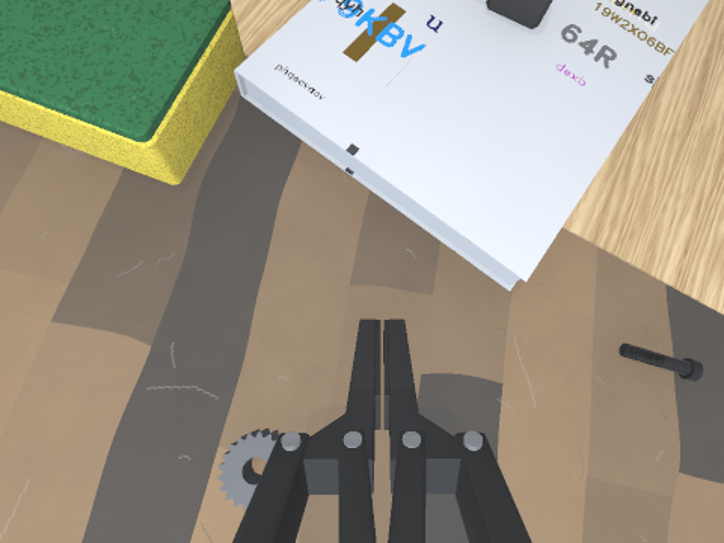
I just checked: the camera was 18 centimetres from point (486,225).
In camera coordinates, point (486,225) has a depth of 18 centimetres.
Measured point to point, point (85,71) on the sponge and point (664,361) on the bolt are 25.9 centimetres apart.
